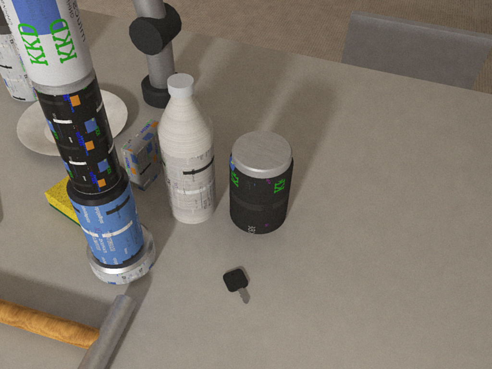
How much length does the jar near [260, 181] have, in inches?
Approx. 5.7in.
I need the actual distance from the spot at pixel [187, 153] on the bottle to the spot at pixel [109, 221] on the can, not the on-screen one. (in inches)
Approx. 4.8in.
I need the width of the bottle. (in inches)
Approx. 2.6in.
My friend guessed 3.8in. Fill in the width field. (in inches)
Approx. 2.6in.
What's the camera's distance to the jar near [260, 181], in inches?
Approx. 21.4in.
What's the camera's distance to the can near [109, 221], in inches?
Approx. 19in.
